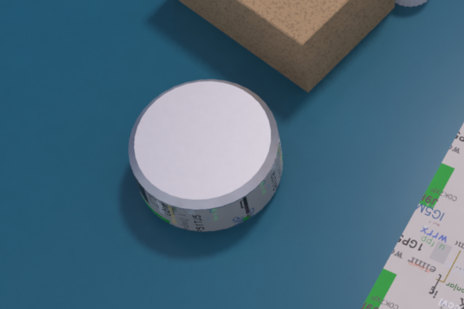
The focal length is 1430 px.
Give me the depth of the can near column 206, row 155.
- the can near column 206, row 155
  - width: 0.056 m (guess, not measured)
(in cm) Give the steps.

Actual span ≈ 8.4 cm
Edge pixels: (136, 180), (277, 130)
Span in the image = √((277 − 136)² + (180 − 130)²) = 150 px
Depth = focal length × actual span ÷ span in the image = 1430 × 8.4 ÷ 150 = 80.1 cm
